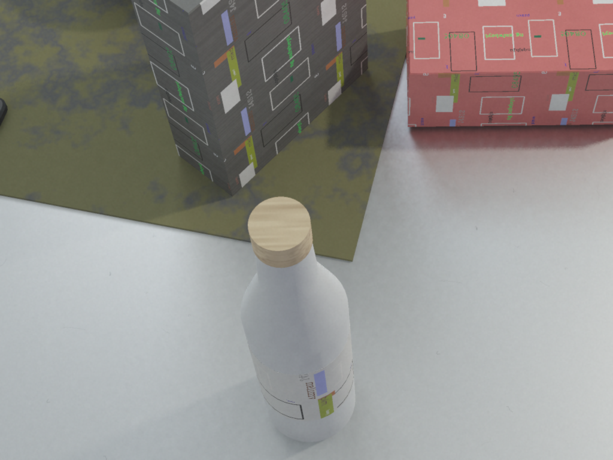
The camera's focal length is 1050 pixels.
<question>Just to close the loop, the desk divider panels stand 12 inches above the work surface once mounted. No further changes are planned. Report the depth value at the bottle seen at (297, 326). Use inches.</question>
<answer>Roughly 21.8 inches from the viewpoint.</answer>
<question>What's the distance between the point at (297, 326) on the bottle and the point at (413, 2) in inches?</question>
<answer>It comes to 12.9 inches.</answer>
